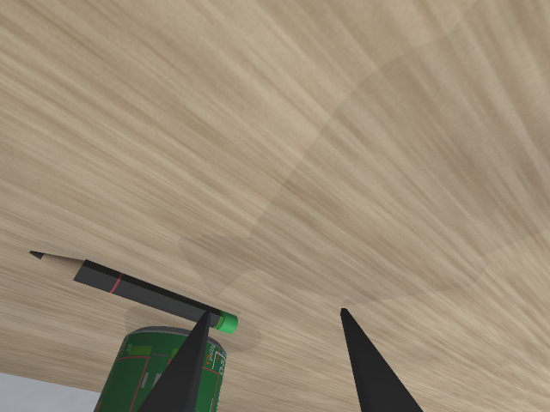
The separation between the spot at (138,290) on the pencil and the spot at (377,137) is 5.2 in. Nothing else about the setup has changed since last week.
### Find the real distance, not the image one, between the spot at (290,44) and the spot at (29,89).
2.8 in

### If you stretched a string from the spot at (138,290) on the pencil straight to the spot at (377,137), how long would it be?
5.2 in

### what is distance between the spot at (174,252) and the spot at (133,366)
4 in

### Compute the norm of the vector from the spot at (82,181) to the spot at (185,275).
2.6 in

